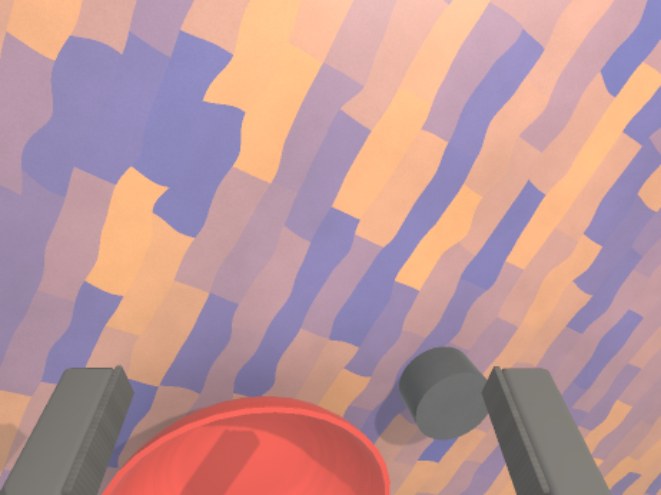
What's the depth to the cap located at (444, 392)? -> 0.219 metres.
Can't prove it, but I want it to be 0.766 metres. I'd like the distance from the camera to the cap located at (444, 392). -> 0.219 metres.
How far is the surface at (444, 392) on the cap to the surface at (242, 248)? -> 0.128 metres.
